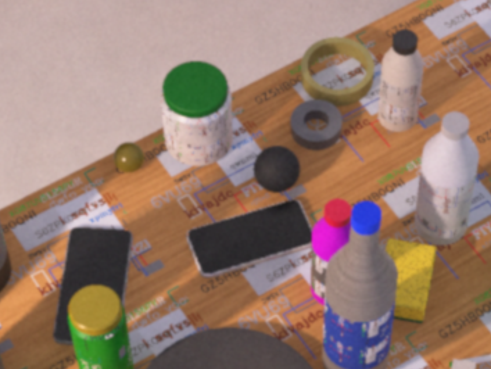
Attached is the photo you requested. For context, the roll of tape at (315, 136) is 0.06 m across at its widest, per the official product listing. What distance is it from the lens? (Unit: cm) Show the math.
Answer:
True size ~ 6.0 cm (from the question)
Edge pixels: (290, 124), (341, 124)
Size in the image = 341 - 290 = 51 px
Focal length ~ 1660 px
Distance from the camera = focal length * true size / size in the image = 1660 * 6.0 / 51 = 195.3 cm
